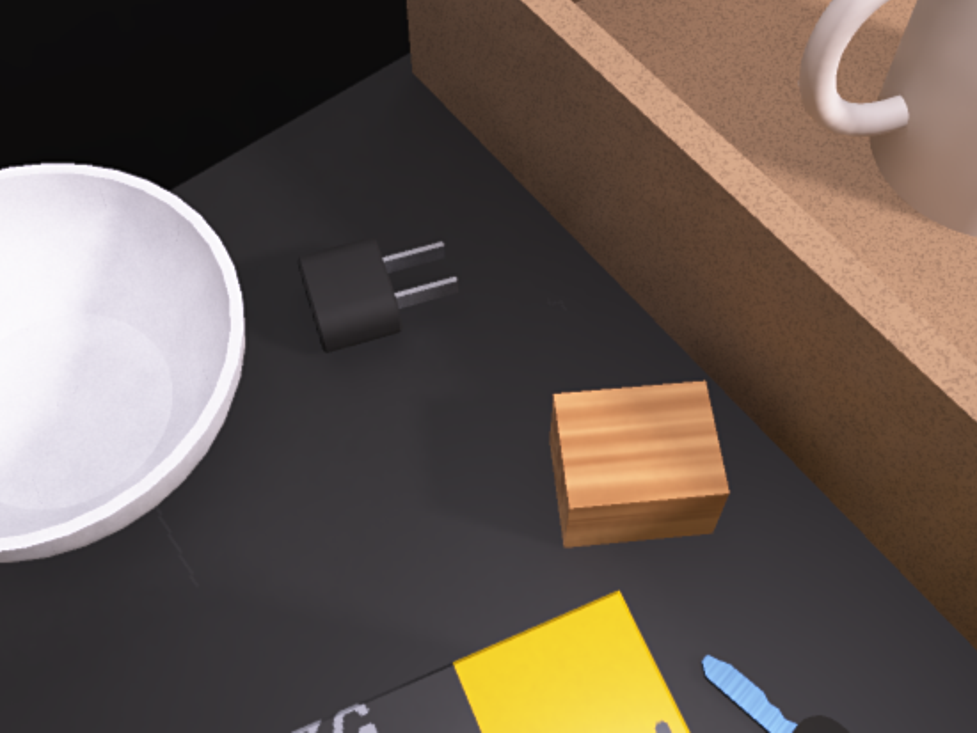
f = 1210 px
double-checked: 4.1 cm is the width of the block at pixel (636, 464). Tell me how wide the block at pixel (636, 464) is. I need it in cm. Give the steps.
Real size = 4.1 cm (as stated)
Answer: 4.1 cm
